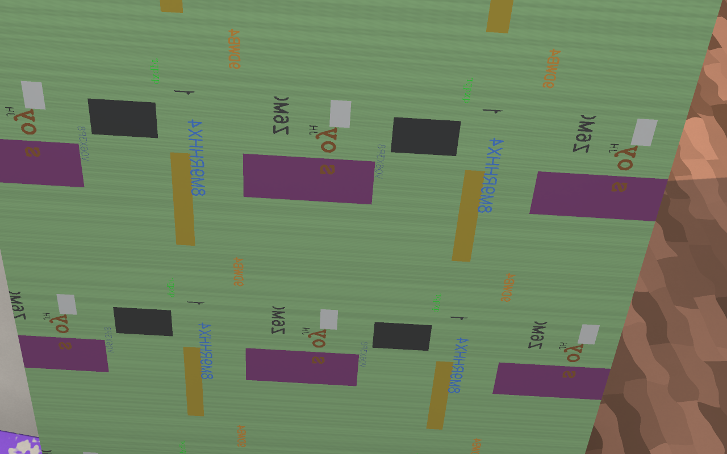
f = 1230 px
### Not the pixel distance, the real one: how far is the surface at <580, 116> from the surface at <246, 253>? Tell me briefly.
Around 0.11 m, point to point.

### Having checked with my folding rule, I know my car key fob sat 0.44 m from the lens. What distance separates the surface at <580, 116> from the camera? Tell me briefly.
About 0.34 m.

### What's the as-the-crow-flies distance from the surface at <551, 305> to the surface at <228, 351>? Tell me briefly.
0.11 m or so.

